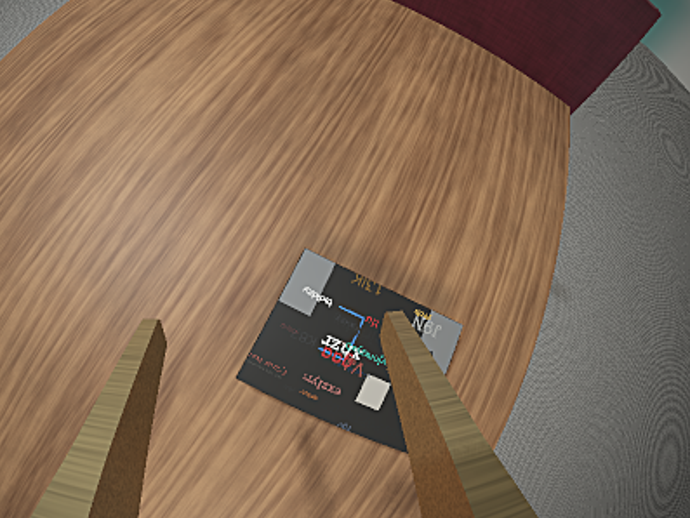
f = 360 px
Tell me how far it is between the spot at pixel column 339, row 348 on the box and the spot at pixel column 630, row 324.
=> 2.026 m
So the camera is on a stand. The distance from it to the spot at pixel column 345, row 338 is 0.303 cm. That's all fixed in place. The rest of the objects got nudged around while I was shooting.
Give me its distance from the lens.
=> It looks closer to 0.303 m, so I'd double-check that 0.303 cm.
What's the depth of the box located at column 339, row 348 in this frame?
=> 0.3 m
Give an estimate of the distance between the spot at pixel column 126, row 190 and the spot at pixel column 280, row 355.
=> 0.233 m
